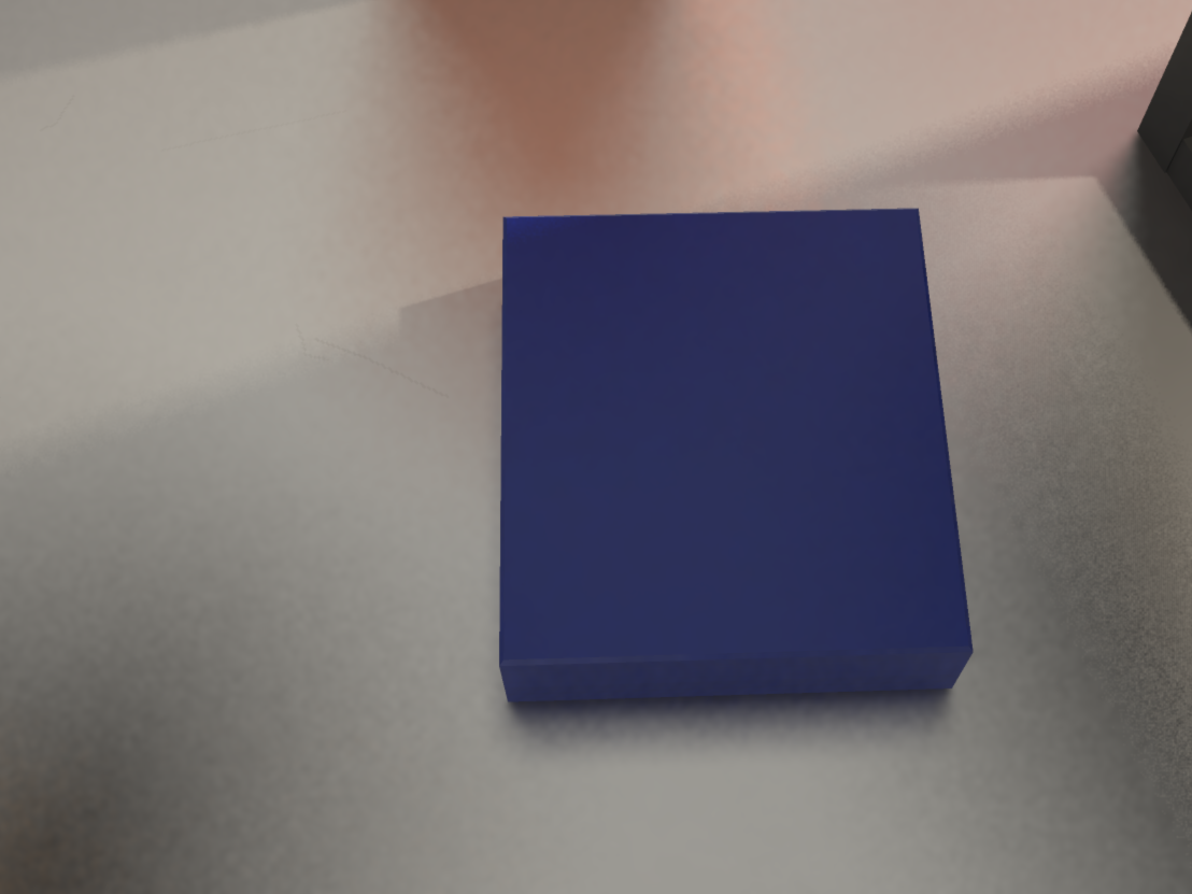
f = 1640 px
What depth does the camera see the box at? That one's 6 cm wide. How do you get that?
Actual size = 6.0 cm (from the question)
Edges: (502, 459), (947, 446)
Size in pixels = √((947 - 502)² + (459 - 446)²) = 445 px
Depth = focal length × actual size / size in pixels = 1640 × 6.0 / 445 = 22.1 cm
